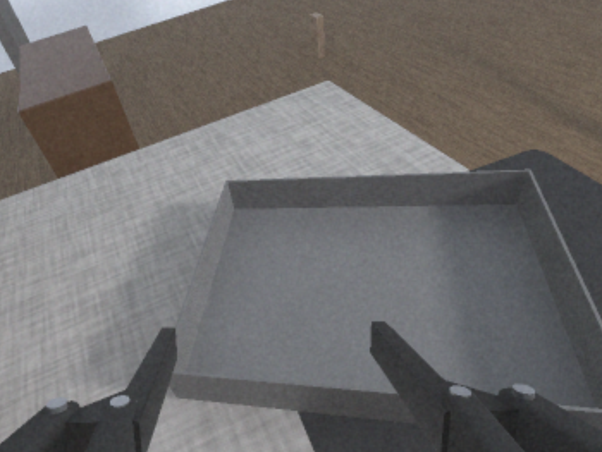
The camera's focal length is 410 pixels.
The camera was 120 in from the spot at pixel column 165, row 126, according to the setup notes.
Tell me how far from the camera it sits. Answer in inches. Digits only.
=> 120
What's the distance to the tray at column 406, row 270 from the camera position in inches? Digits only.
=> 17
